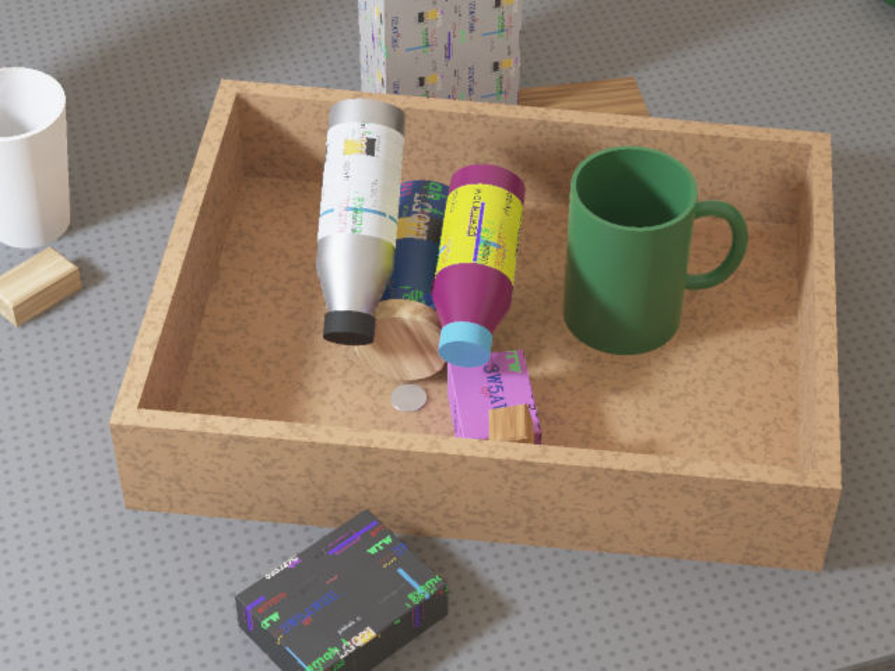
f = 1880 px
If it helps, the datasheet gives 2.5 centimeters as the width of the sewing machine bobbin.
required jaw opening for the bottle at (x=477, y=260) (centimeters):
4.6
